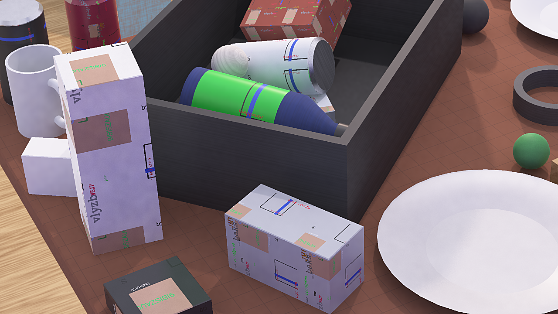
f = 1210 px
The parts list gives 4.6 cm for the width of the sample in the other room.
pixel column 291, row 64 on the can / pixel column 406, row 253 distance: 28.7 cm.
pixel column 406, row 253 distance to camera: 120.3 cm.
